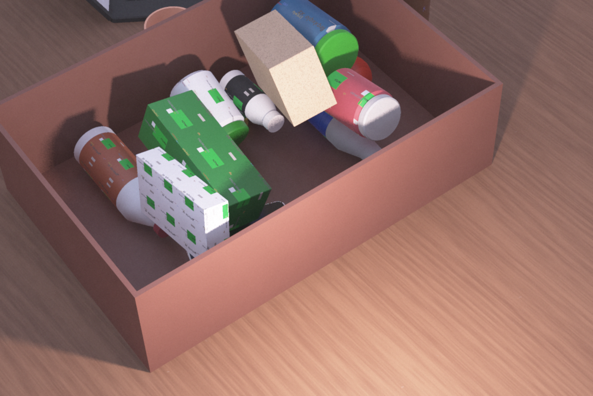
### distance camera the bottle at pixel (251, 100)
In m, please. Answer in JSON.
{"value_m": 1.9}

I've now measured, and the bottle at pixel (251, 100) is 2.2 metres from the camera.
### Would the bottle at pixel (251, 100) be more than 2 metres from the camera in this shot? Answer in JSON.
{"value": true}

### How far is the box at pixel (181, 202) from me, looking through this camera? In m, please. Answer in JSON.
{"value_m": 1.9}

